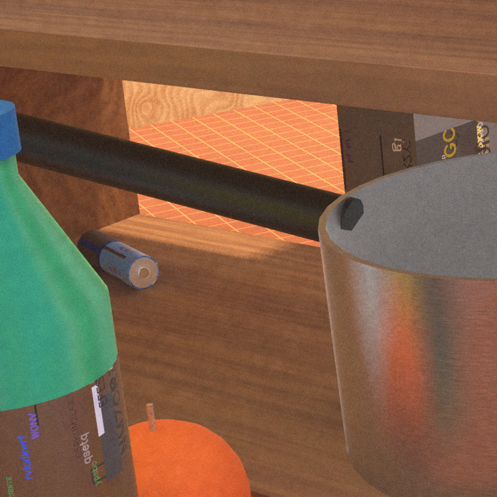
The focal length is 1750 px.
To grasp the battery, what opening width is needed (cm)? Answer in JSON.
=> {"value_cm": 1.8}
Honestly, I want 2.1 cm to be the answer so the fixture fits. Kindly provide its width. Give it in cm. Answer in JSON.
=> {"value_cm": 1.8}
